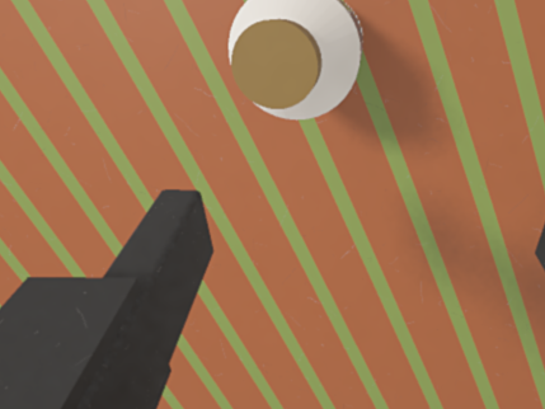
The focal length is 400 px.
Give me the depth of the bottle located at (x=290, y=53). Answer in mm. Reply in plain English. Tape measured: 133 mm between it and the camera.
No need to estimate: it's 133 mm.

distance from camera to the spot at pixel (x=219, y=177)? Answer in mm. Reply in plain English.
That's 304 mm.

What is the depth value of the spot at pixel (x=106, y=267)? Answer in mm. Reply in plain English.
Depth: 364 mm.

